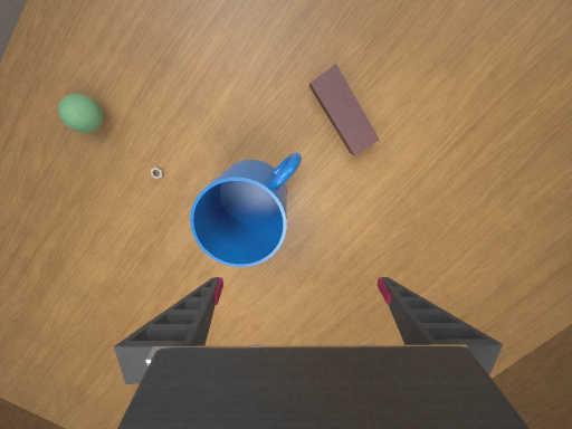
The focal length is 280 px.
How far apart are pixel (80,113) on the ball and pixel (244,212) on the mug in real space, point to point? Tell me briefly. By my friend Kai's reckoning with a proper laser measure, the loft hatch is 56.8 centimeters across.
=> The distance from pixel (80,113) on the ball to pixel (244,212) on the mug is 19.9 centimeters.
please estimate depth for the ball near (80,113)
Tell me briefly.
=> The depth of the ball near (80,113) is 28.2 centimeters.
